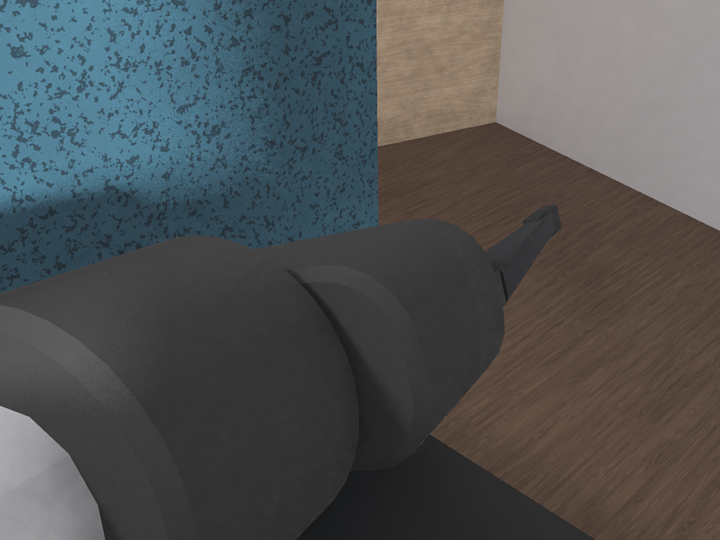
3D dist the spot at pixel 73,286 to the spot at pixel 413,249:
78 mm
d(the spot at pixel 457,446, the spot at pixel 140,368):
1713 mm
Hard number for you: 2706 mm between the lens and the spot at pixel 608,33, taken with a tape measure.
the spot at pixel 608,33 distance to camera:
2706 mm
